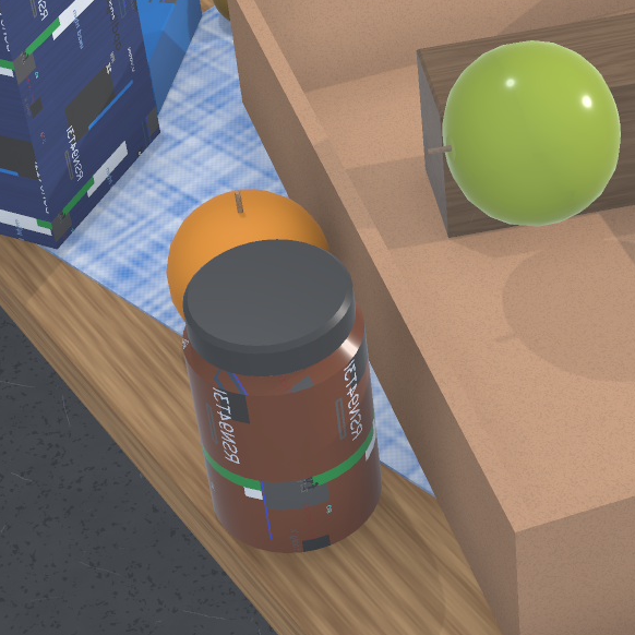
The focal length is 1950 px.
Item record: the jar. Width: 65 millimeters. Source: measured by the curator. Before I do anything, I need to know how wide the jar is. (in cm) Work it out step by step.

True size = 6.5 cm (from the question)
No estimate is needed, so the answer is 6.5 cm.
